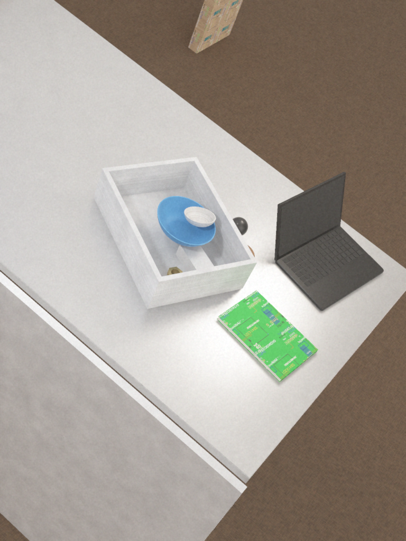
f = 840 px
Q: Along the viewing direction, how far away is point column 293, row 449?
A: ~3.05 m
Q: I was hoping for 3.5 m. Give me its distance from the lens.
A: ~3.05 m
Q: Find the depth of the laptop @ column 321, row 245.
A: ~2.55 m
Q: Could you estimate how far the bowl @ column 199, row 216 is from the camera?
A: ~2.38 m
